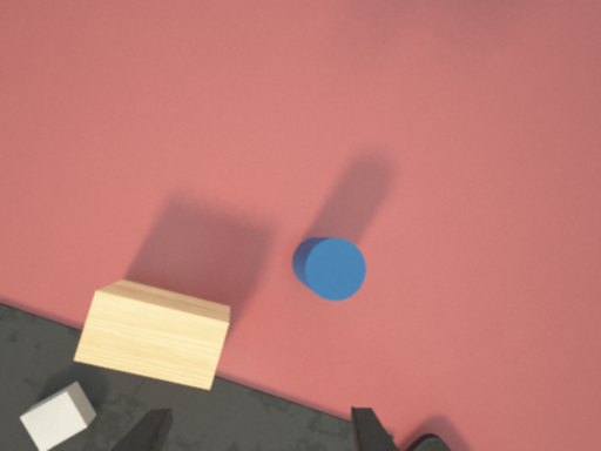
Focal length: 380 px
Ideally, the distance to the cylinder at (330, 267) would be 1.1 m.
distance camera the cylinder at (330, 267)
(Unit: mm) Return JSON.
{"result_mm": 187}
